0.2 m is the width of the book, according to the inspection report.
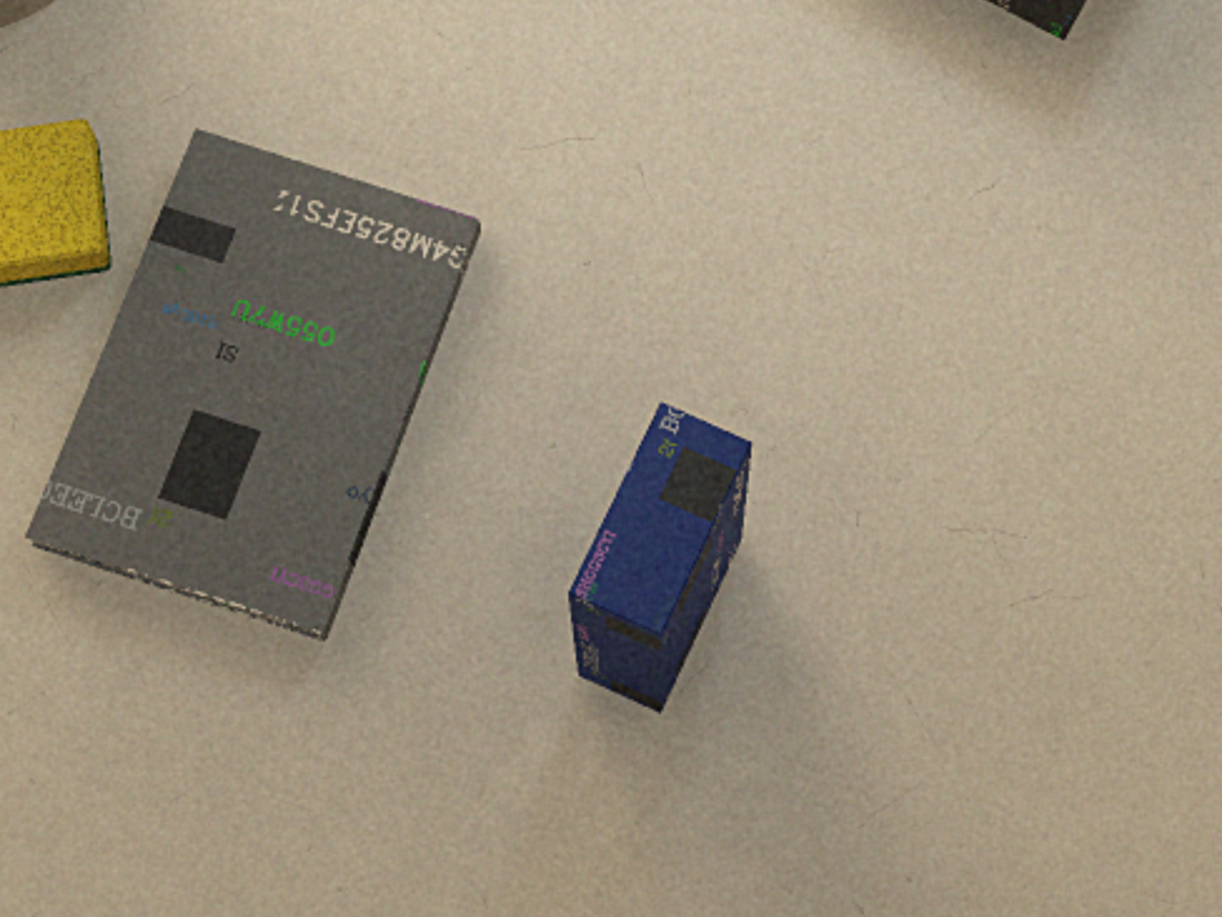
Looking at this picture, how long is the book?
0.29 m.
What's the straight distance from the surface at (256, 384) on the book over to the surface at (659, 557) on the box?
0.38 m.
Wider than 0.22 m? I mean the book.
Nope.
